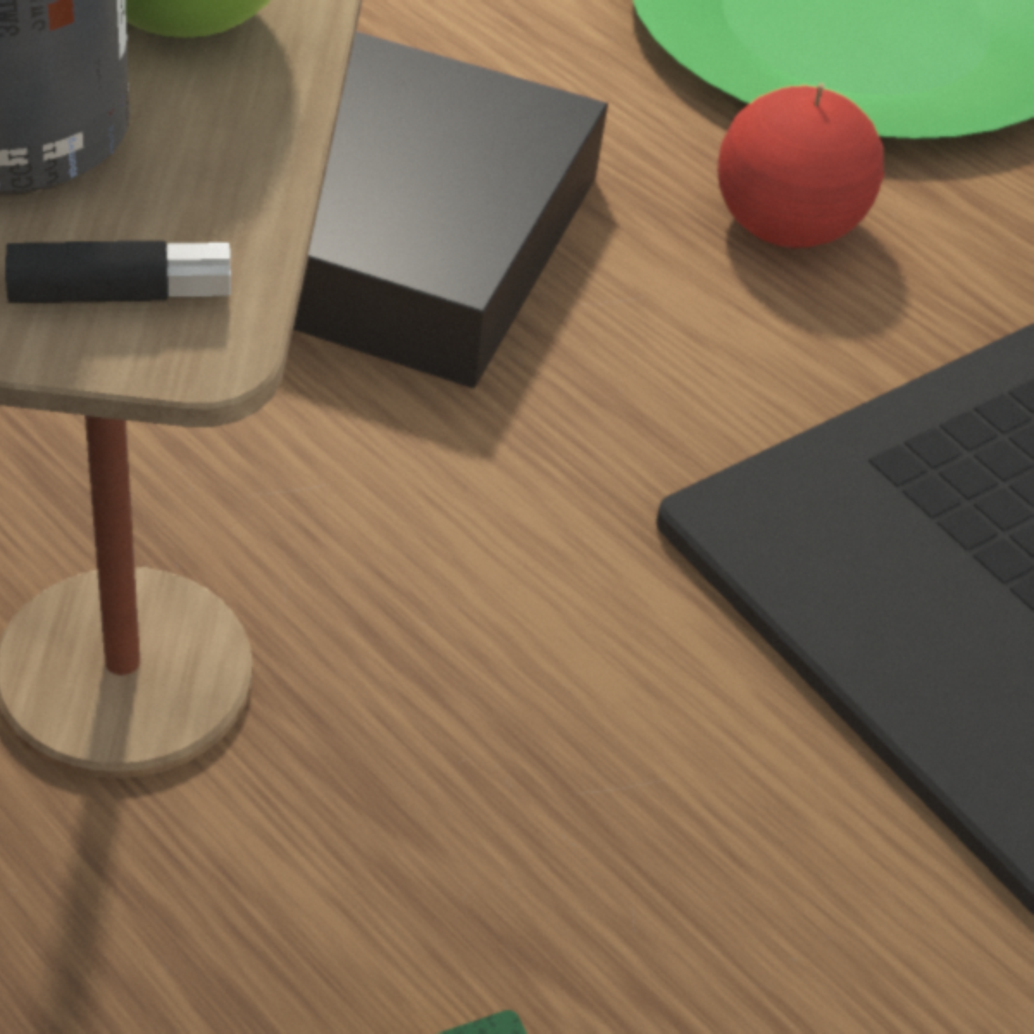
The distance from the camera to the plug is 46.7 centimeters.
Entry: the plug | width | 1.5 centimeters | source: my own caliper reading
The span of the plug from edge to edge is 1.5 centimeters.
